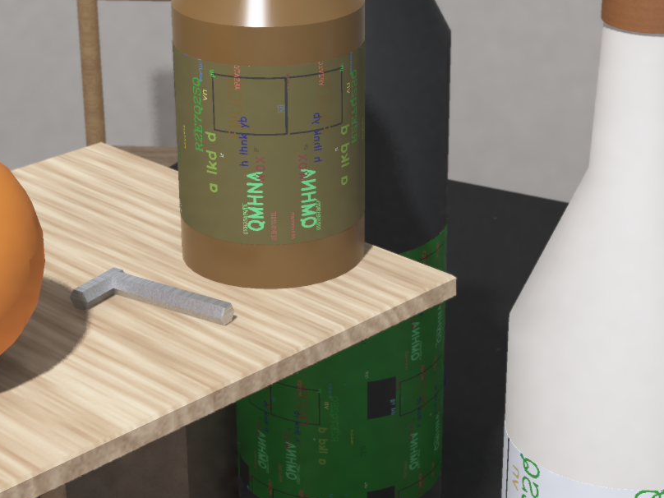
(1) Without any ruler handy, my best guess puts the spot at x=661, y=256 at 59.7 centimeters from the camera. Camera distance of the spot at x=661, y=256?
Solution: 48.2 centimeters
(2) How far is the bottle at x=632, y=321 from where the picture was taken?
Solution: 48.3 centimeters
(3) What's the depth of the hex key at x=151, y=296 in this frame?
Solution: 50.5 centimeters
